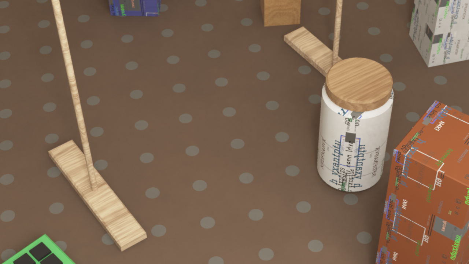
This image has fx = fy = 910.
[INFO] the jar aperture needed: 69 mm
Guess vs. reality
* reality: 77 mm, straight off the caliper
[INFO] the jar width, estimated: 77 mm
